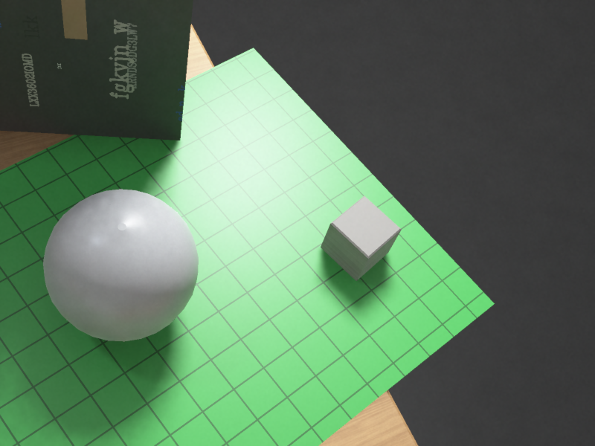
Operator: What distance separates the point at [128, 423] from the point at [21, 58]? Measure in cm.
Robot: That's roughly 17.4 cm.
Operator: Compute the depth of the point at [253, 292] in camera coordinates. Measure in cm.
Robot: Close to 39.6 cm.
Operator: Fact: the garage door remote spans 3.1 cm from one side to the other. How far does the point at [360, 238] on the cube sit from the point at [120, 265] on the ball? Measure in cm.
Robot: roughly 12.5 cm
